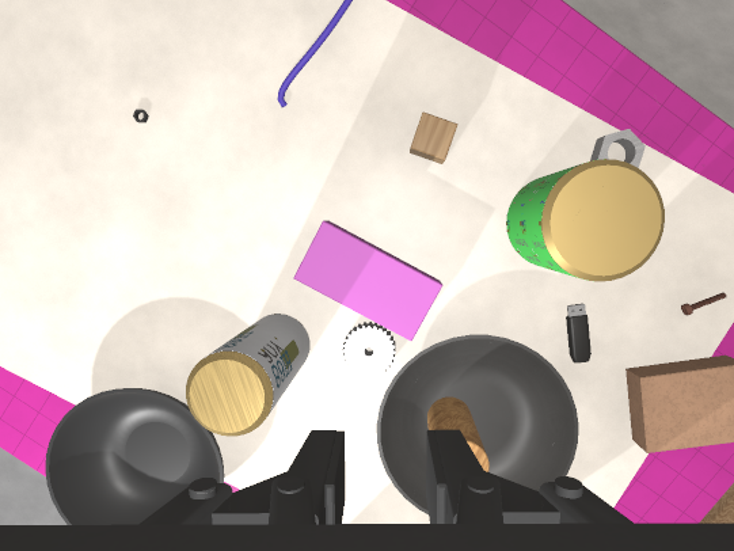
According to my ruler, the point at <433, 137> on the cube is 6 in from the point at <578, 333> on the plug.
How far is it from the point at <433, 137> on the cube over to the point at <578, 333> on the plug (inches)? 6 in
